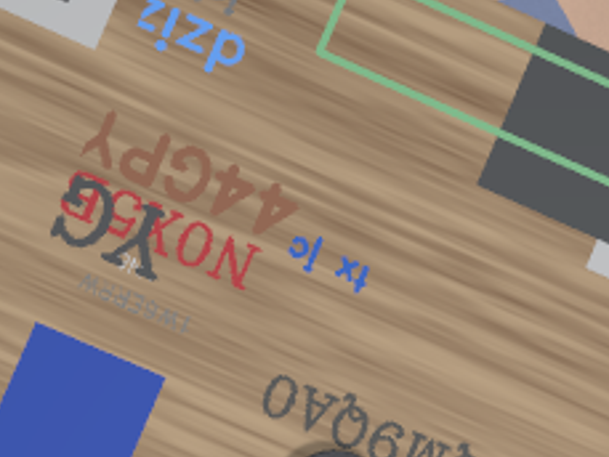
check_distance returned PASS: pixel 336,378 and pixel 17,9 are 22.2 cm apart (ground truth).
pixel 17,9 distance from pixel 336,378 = 22.2 cm.
